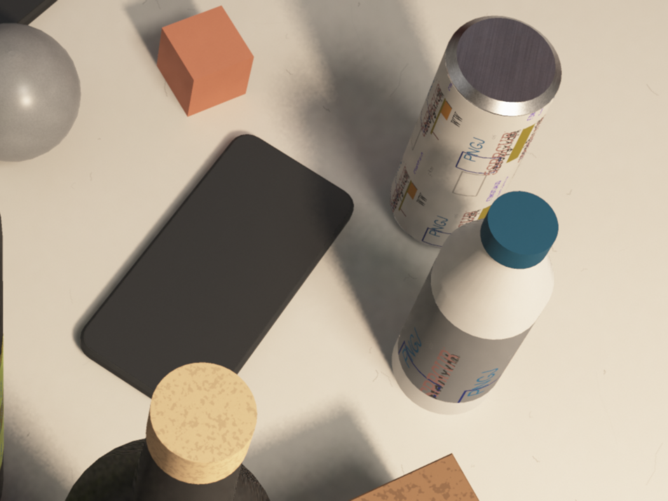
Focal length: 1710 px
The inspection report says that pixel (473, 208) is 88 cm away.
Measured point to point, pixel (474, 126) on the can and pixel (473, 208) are 8 cm apart.
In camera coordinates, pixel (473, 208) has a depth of 88 cm.
